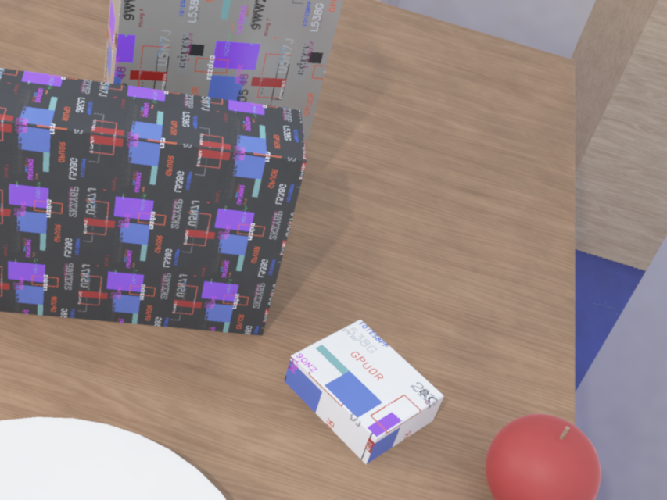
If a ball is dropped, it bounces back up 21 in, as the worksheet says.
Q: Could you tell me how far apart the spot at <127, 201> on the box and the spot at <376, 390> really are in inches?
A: It's about 8.2 in.
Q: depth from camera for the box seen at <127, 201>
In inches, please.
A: I'd say 24.2 in.
